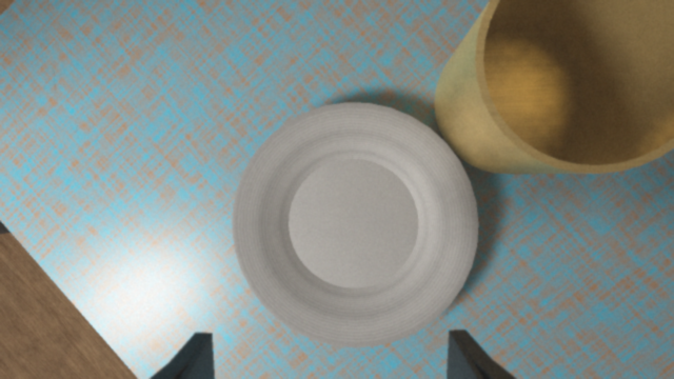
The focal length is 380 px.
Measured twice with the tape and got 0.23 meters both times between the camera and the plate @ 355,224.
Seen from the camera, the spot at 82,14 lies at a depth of 0.244 meters.
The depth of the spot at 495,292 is 0.228 meters.
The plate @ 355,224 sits 0.23 meters from the camera.
